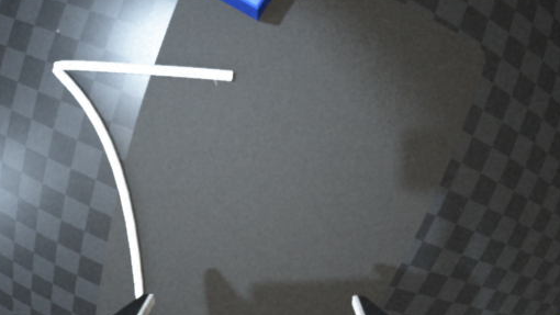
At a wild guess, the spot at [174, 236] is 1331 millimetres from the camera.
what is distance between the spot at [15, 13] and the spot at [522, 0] 388 millimetres
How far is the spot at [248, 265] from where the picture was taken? 236 millimetres
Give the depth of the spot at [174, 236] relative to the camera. 229 millimetres
